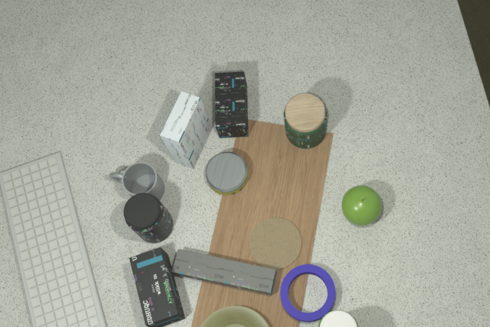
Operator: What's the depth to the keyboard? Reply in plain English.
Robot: Roughly 139cm.
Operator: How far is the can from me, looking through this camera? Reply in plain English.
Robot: Its depth is about 142cm.
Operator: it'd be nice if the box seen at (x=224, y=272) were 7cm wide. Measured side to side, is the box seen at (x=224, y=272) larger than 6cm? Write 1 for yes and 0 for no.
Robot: 0
